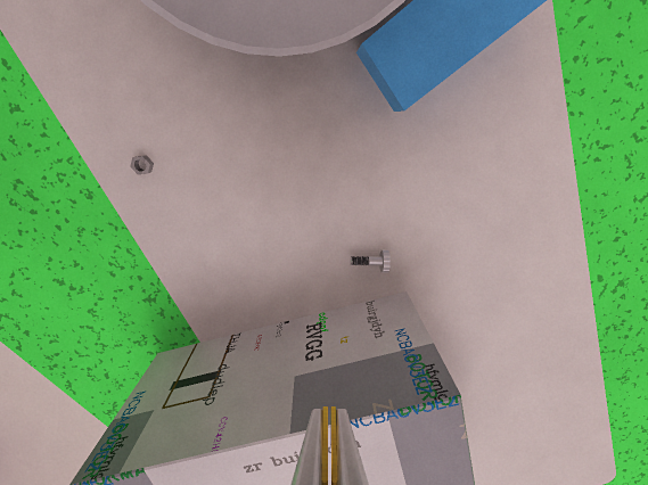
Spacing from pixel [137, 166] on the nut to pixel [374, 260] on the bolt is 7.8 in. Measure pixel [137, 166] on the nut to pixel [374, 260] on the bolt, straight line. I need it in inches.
7.8 in
